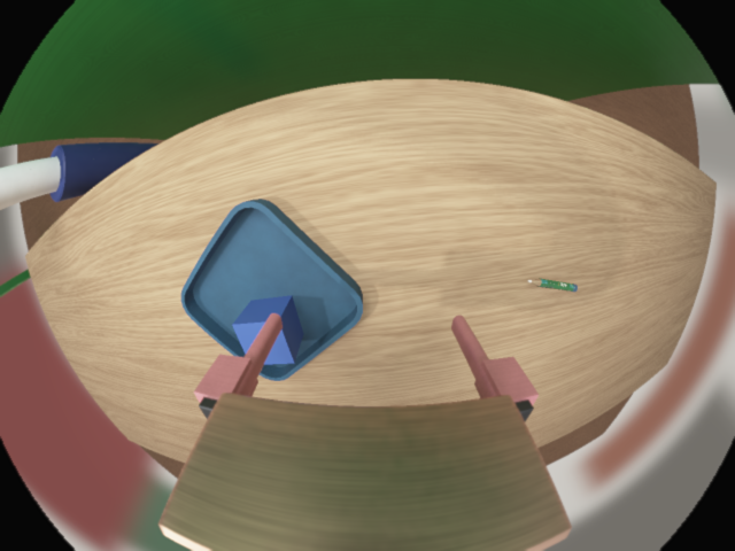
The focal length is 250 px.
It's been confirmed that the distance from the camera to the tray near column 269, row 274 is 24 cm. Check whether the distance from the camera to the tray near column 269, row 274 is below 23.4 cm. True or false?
False.

